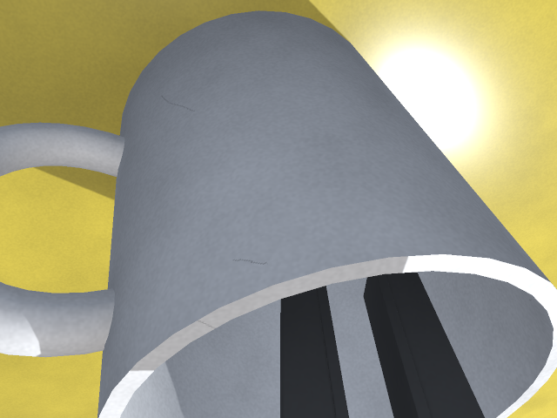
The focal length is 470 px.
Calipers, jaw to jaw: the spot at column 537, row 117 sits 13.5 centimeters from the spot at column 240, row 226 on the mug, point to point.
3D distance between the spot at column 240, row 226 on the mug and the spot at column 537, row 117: 13.5 centimeters
